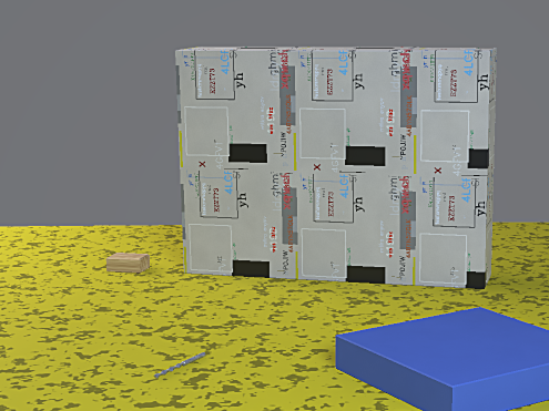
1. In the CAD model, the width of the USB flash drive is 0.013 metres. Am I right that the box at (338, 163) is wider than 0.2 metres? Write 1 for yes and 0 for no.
1
